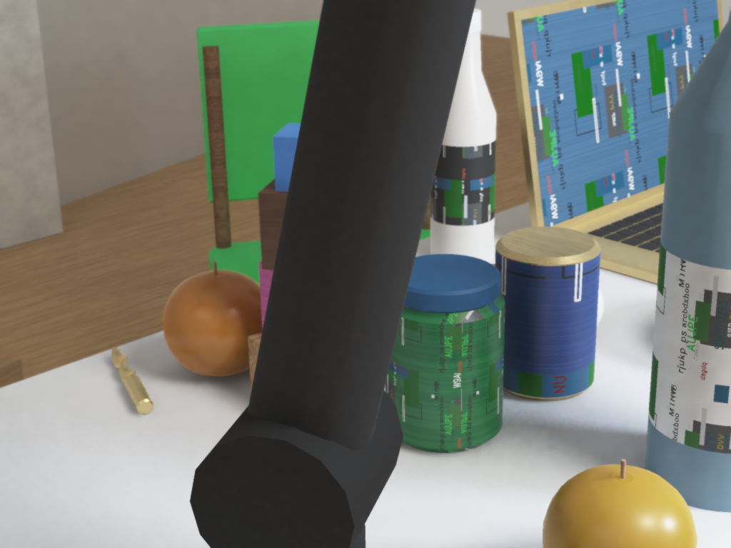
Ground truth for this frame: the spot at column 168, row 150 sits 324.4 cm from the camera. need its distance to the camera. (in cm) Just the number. 324.4
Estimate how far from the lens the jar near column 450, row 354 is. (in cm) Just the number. 57.3
